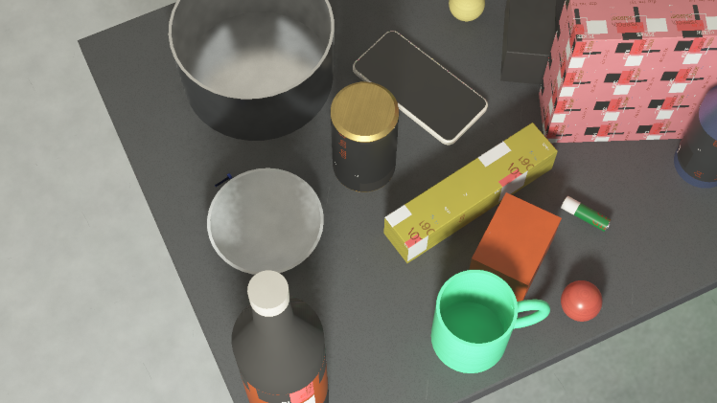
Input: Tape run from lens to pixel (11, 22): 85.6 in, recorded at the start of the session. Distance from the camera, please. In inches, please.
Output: 85.6 in
